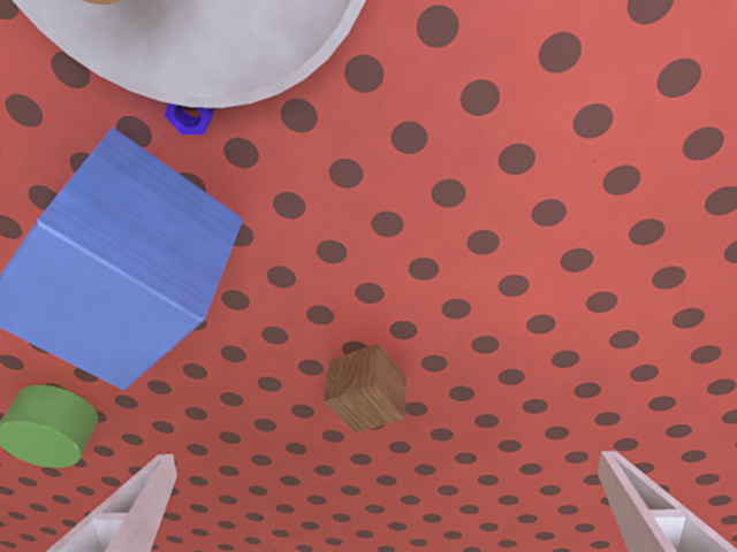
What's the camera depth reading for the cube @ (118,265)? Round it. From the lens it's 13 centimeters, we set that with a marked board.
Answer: 13 centimeters
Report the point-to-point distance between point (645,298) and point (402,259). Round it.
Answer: ~7 centimeters
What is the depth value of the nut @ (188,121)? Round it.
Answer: ~15 centimeters
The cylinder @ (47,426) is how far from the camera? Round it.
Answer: ~22 centimeters
